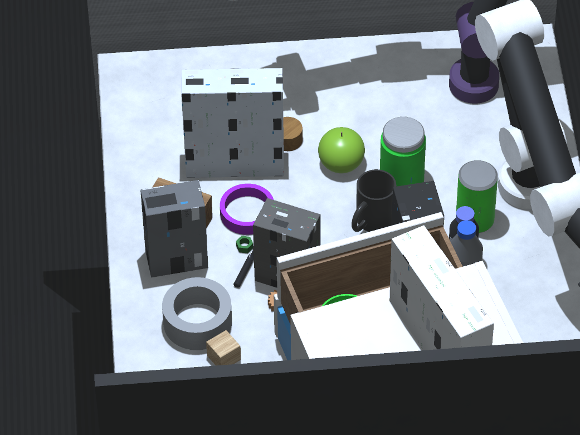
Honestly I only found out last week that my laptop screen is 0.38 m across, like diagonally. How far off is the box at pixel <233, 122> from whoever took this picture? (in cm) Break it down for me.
Real size ≈ 16.8 cm
Endpoints: (183, 123), (283, 122)
Size in the image = √((283 − 183)² + (123 − 122)²) = 100 px
Focal length ≈ 2700 px
Depth = focal length × real size ÷ size in the image = 2700 × 16.8 ÷ 100 = 453.6 cm
